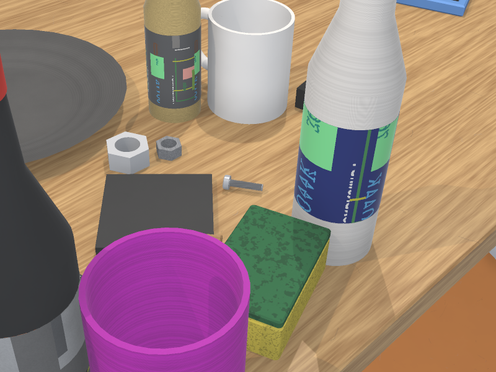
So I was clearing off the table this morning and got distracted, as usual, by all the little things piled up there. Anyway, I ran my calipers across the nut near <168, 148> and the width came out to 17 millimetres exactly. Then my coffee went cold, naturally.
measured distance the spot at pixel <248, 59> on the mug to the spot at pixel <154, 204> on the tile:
127 millimetres.
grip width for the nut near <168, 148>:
17 millimetres.
